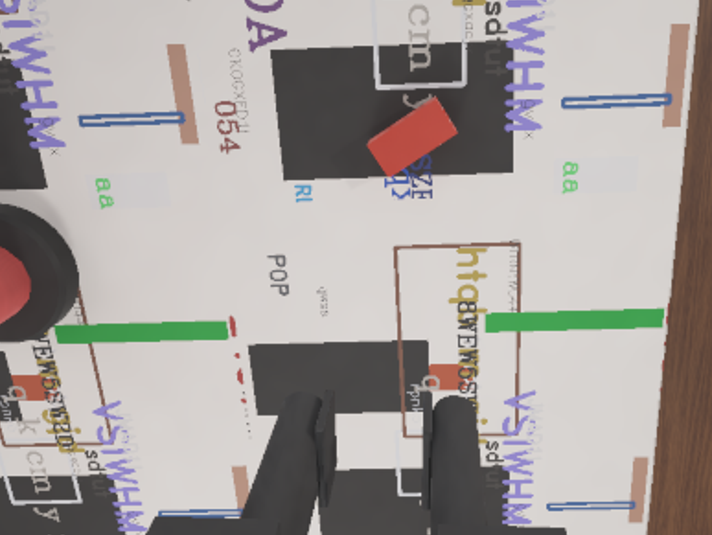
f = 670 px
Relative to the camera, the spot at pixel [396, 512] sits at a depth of 19.5 in.
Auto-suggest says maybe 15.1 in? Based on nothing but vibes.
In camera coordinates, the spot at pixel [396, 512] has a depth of 19.5 in.
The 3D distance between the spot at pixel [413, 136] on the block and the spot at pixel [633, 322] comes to 7.6 in.
